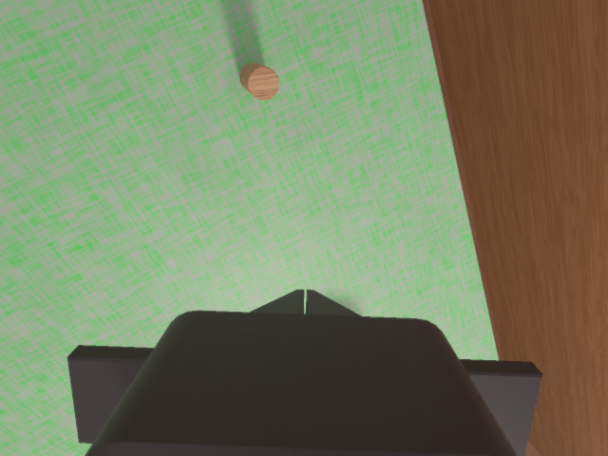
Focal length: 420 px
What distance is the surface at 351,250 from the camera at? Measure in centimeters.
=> 47.5 centimetres.
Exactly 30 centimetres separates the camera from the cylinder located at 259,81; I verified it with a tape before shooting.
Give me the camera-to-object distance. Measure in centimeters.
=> 30 centimetres.
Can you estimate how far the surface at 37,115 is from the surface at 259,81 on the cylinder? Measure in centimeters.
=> 17.4 centimetres.
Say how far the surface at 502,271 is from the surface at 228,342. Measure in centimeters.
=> 123 centimetres.
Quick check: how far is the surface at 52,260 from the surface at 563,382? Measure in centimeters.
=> 124.7 centimetres.
